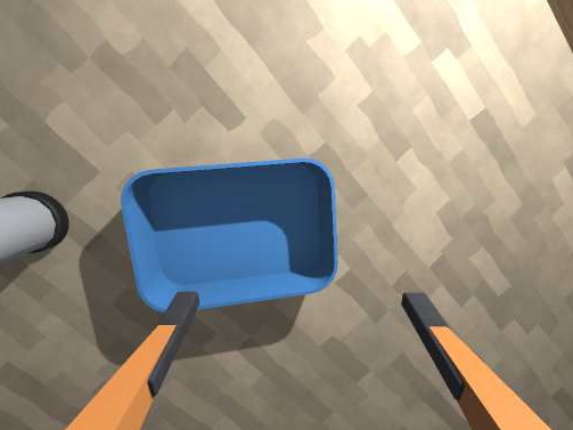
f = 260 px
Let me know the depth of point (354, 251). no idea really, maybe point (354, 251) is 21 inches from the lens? Approximately 18.4 inches
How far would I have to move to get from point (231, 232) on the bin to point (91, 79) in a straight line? Approximately 11.6 inches
